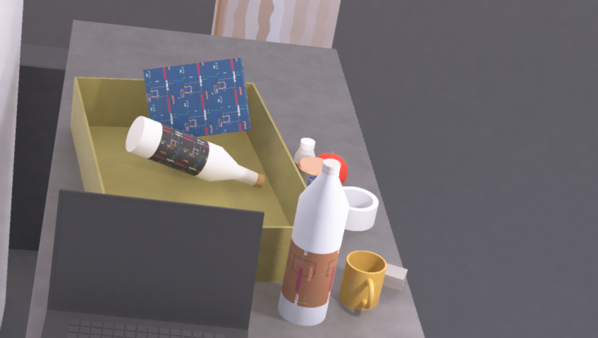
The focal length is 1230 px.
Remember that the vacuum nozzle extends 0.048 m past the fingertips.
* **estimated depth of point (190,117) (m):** 2.56
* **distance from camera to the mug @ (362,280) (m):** 2.24
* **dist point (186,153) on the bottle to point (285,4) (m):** 1.81
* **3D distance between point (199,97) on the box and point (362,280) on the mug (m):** 0.58
